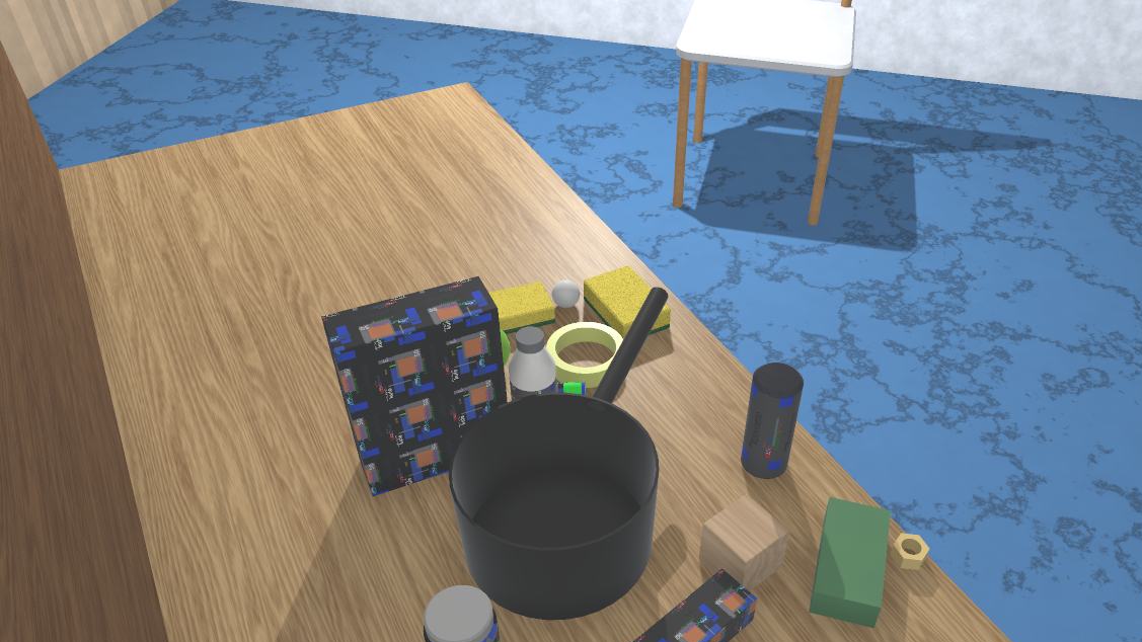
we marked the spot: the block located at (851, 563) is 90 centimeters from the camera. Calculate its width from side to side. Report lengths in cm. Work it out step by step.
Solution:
Distance ≈ 90.0 cm (your figure)
Endpoints: (817, 556), (884, 567)
Apparent size = √((884 − 817)² + (567 − 556)²) = 68 px
Focal length ≈ 920 px
Real size = distance × apparent size ÷ focal length = 90.0 × 68 ÷ 920 = 6.7 cm
